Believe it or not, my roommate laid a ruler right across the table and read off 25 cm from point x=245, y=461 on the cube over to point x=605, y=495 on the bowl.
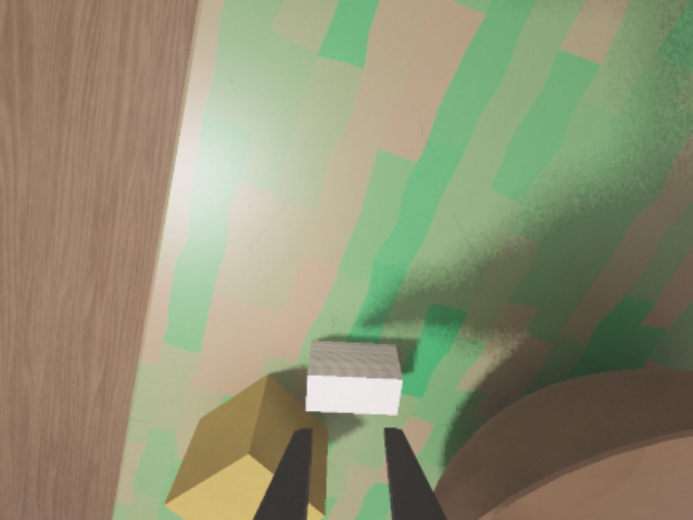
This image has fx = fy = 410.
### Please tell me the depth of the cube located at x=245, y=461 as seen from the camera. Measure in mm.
approximately 183 mm

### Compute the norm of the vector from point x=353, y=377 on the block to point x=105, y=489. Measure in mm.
approximately 2083 mm

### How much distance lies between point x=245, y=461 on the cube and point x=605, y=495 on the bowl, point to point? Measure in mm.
250 mm

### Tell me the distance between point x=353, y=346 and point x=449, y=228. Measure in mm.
approximately 81 mm

